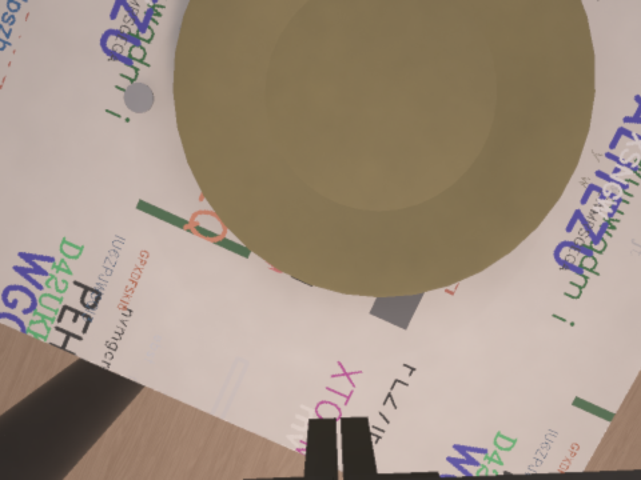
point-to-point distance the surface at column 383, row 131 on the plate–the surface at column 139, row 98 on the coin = 7 inches
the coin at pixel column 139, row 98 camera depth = 14 inches
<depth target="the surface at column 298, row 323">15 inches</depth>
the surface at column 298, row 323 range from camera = 15 inches
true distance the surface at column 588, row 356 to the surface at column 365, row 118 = 9 inches
